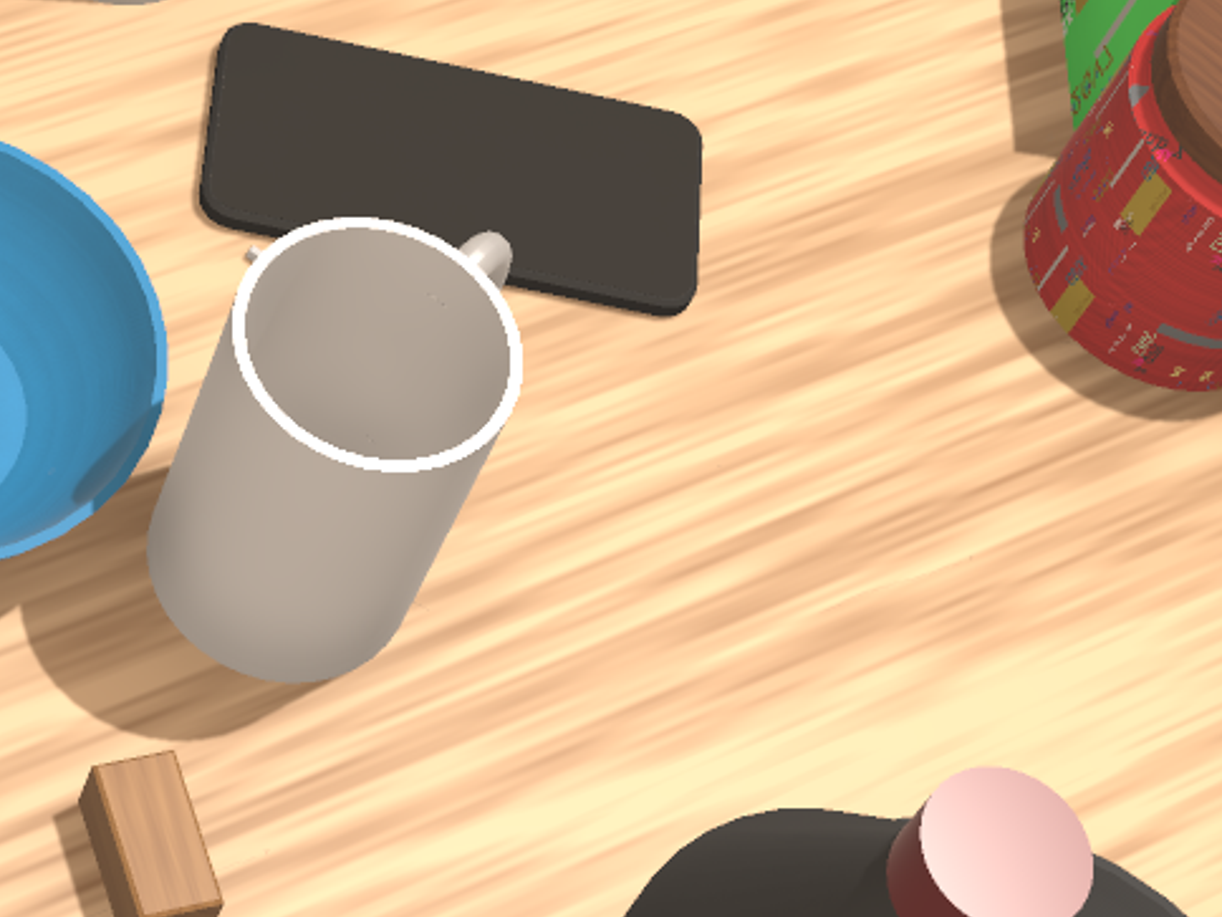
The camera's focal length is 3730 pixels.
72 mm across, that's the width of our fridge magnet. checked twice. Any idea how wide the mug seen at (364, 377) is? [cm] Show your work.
Distance from the camera ~ 89.2 cm
Edges: (200, 388), (468, 491)
Span in the image = sqrt((468 - 200)**2 + (491 - 388)**2) = 287 px
Real span = distance from the camera * span in the image / focal length = 89.2 * 287 / 3730 = 6.9 cm
